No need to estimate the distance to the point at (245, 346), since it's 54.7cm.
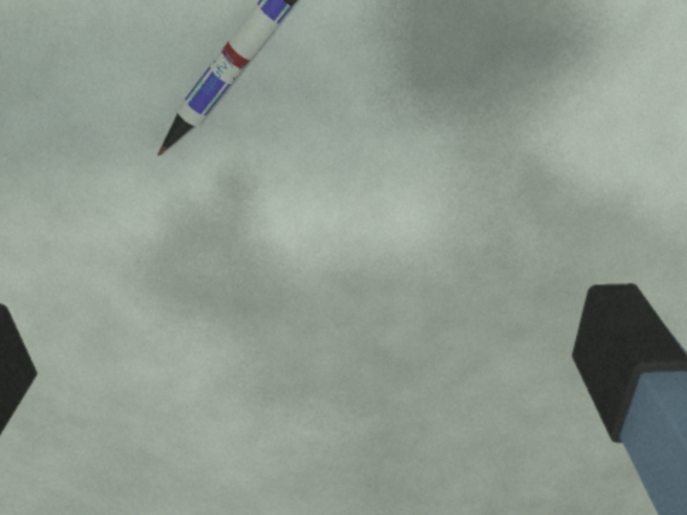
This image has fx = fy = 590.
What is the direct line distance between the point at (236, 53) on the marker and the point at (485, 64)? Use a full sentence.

The 3D distance between the point at (236, 53) on the marker and the point at (485, 64) comes to 17cm.

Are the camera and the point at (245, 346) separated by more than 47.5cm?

Yes.

